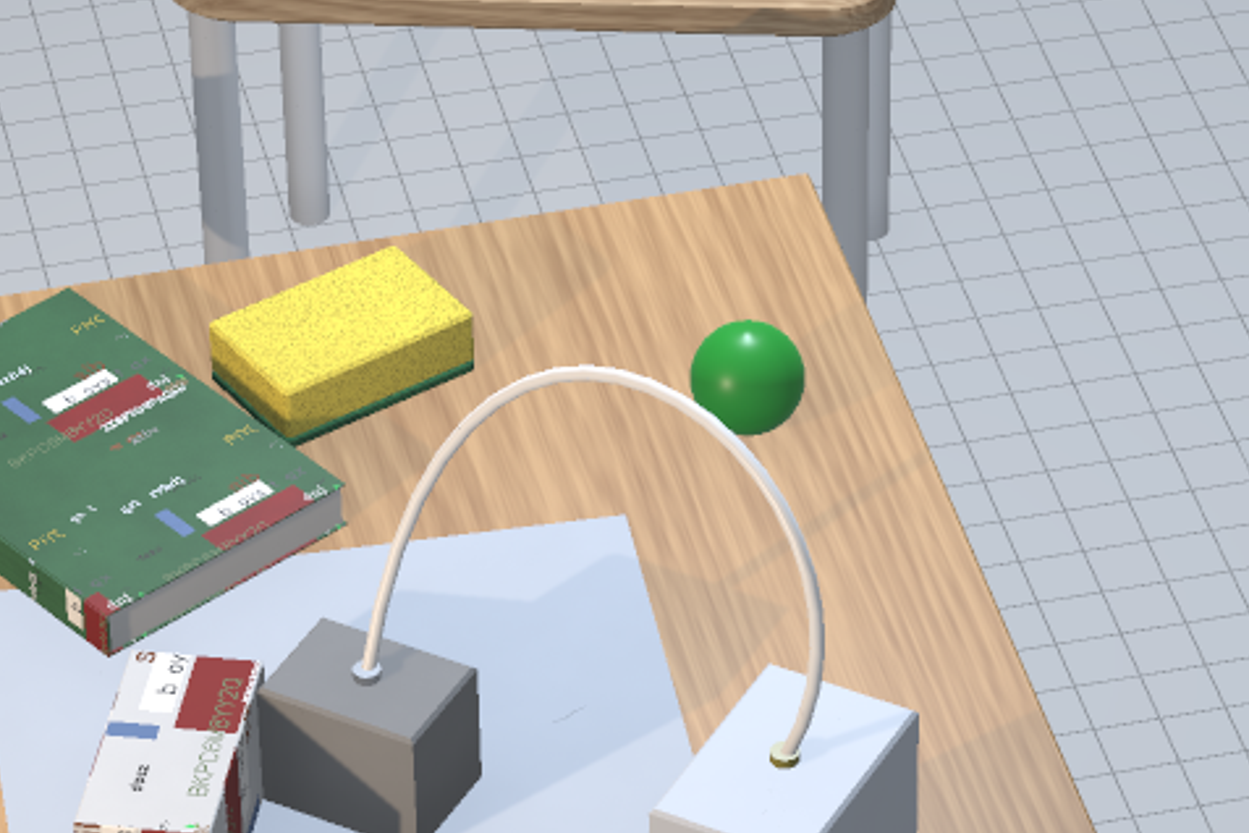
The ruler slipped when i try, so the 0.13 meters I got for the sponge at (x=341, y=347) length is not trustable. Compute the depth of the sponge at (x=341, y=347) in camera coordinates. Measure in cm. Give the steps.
True span ≈ 12.1 cm
Edges: (229, 395), (452, 299)
Span in the image = √((452 - 229)² + (395 - 299)²) = 243 px
Focal length ≈ 6880 px
Distance from the camera = focal length · true span / span in the image = 6880 · 12.1 / 243 = 342.6 cm
